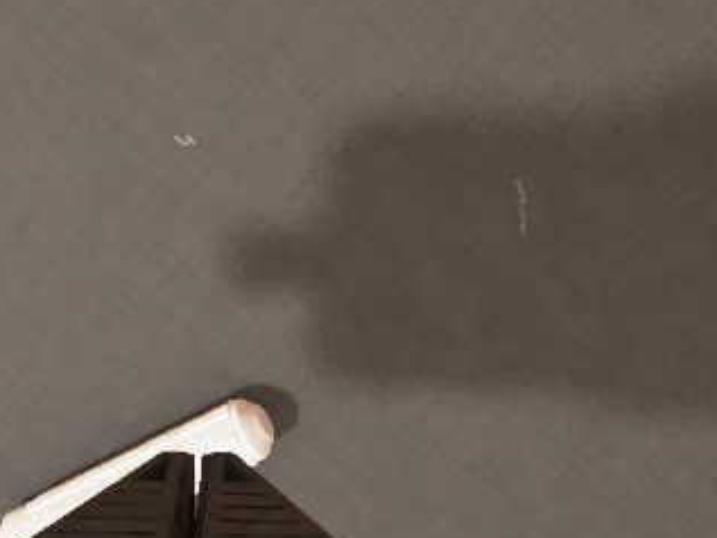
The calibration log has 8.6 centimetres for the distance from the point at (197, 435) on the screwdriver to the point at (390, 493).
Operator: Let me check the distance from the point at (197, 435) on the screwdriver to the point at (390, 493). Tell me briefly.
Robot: From what you told me, 8.6 centimetres.
